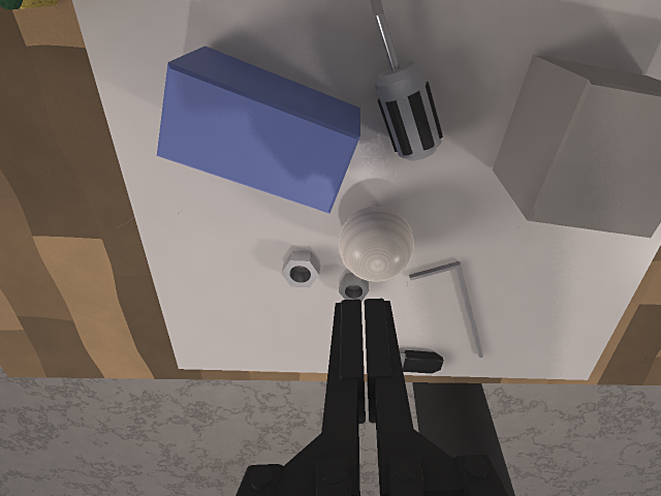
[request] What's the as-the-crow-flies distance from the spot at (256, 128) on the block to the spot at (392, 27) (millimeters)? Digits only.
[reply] 77
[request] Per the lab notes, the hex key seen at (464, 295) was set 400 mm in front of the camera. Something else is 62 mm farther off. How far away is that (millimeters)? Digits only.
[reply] 462
